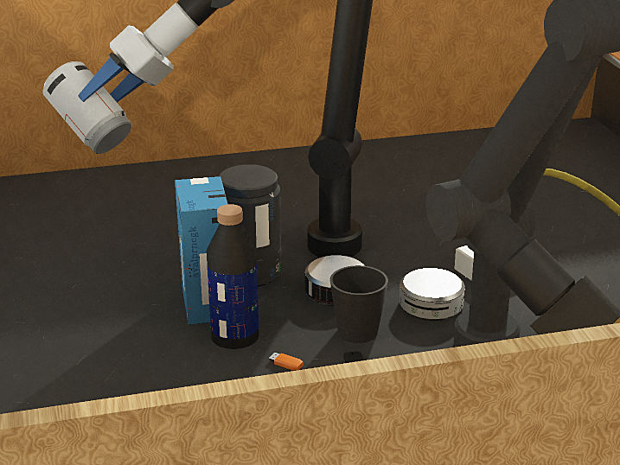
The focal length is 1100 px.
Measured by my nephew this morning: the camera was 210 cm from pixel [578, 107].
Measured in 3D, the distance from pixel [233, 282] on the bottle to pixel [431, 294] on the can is 27.4 cm.
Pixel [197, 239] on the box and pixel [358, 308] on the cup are 22.1 cm apart.
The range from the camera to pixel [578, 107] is 210 cm.
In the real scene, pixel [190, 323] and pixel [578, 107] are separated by 99.4 cm, point to point.
